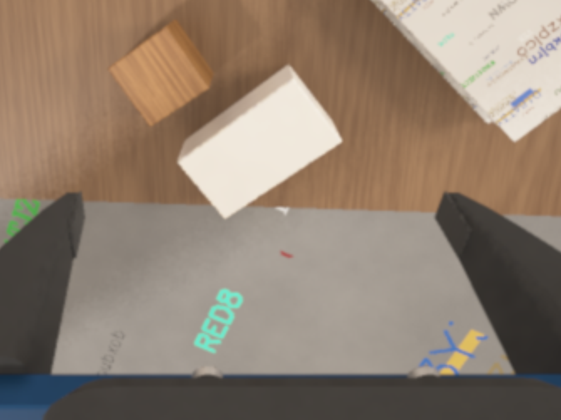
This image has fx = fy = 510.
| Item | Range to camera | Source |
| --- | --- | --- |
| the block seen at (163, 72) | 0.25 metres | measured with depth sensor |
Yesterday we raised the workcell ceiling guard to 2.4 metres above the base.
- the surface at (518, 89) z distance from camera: 0.272 metres.
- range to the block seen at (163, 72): 0.25 metres.
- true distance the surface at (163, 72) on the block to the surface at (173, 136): 0.062 metres.
